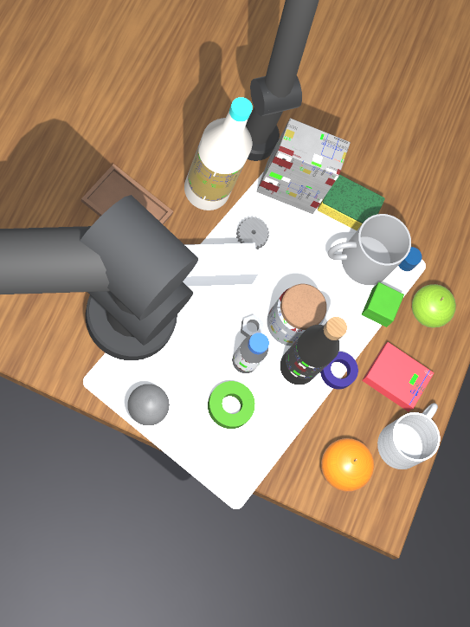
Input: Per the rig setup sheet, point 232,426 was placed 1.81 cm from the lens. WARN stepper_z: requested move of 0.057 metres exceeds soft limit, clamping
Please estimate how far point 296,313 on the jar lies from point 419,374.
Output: 0.24 metres
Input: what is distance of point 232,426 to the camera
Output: About 1.81 metres, going by the photo. Is 1.81 cm a typo?
